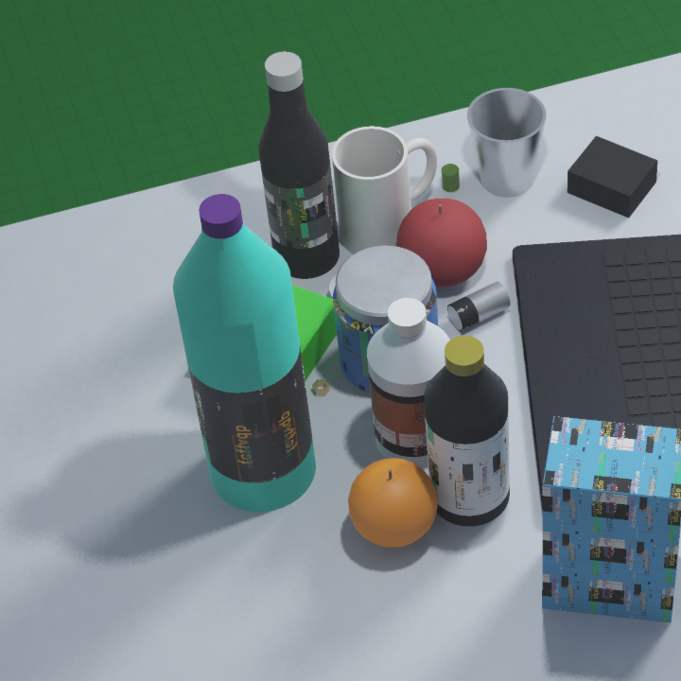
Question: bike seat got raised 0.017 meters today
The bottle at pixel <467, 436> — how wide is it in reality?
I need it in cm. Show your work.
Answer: Distance from the camera ≈ 161.1 cm
Edge pixels: (426, 433), (508, 428)
Size in the image = sqrt((508 - 426)^2 + (433 - 428)^2) = 82 px
Focal length ≈ 2070 px
True size = distance from the camera * size in the image / focal length = 161.1 * 82 / 2070 = 6.4 cm
